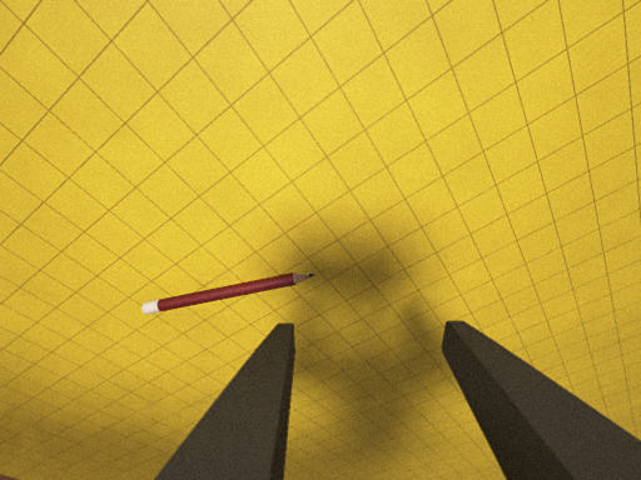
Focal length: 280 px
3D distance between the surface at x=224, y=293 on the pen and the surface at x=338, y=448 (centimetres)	21.8
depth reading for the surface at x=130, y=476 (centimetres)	28.2
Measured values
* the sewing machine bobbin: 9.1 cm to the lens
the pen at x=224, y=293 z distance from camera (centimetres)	15.5
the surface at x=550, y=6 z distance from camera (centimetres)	10.1
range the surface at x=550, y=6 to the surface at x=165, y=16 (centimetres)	13.5
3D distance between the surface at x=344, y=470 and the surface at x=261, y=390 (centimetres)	30.9
